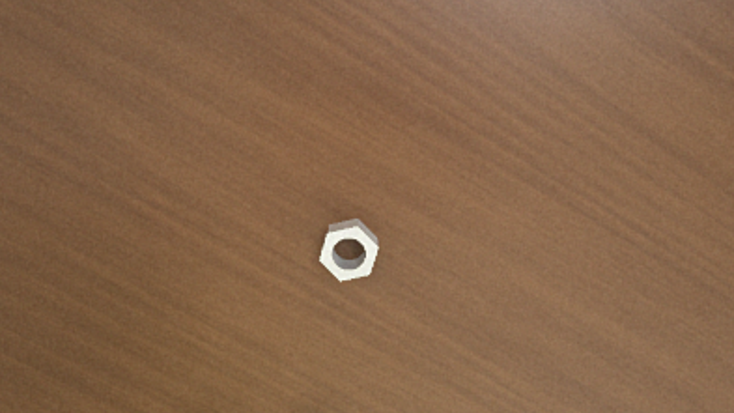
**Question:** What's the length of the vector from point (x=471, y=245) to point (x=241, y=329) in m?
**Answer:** About 0.081 m, straight-line.

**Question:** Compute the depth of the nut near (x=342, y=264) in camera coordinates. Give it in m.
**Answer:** About 0.173 m.

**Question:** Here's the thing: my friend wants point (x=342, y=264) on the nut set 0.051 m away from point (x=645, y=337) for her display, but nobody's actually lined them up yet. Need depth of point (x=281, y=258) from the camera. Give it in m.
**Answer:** Roughly 0.177 m from the viewpoint.

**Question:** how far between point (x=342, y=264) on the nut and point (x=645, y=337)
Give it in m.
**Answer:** About 0.106 m apart.

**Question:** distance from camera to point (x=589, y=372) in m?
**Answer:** Maybe 0.191 m.

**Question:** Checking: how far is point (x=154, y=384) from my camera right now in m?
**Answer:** Close to 0.19 m.

